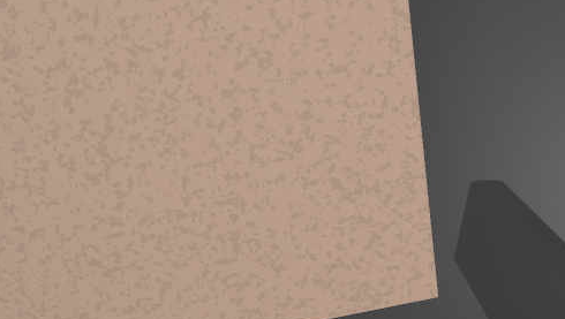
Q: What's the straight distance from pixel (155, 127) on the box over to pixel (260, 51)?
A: roughly 5 centimeters
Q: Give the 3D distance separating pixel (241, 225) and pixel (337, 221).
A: roughly 4 centimeters
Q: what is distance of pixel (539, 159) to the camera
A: roughly 29 centimeters
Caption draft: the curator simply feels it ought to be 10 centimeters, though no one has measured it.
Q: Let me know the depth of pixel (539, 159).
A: roughly 29 centimeters
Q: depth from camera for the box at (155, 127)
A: roughly 22 centimeters
